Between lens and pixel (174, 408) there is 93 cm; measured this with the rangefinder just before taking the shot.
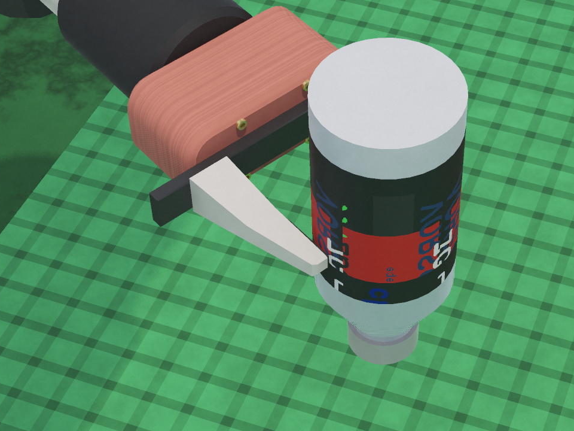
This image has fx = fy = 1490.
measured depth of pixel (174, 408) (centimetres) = 93
